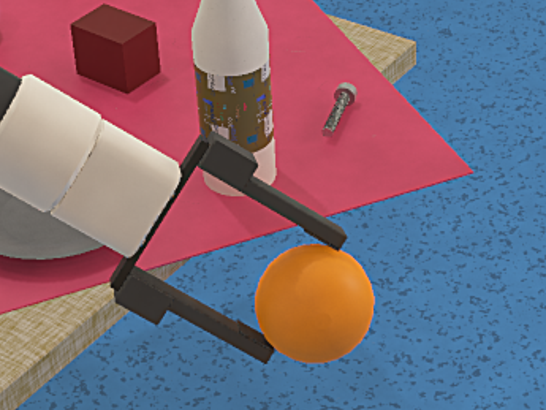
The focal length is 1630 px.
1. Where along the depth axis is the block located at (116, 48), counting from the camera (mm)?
1441 millimeters
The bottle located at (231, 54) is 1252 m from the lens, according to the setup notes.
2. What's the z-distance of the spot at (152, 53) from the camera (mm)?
1472 millimeters
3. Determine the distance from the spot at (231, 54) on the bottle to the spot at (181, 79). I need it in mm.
234 millimeters
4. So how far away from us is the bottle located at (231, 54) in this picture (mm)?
1252 m can't be right. It looks like about 1252 millimeters.
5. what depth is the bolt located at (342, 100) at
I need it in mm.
1415 millimeters
